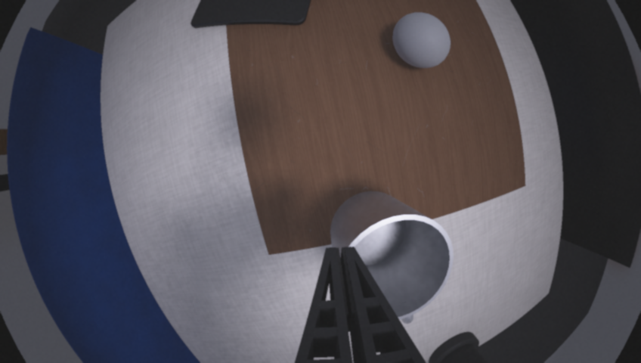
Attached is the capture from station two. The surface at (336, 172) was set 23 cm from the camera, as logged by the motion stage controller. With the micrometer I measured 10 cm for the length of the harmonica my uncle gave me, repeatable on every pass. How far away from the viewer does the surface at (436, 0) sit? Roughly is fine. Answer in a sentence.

The distance from the camera to the surface at (436, 0) is 20 cm.

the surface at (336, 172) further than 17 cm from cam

yep

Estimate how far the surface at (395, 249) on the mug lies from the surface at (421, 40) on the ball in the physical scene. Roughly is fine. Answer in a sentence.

The segment joining the surface at (421, 40) on the ball and the surface at (395, 249) on the mug has a length of 23 cm.

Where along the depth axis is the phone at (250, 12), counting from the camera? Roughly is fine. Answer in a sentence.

The phone at (250, 12) is at a depth of 20 cm.

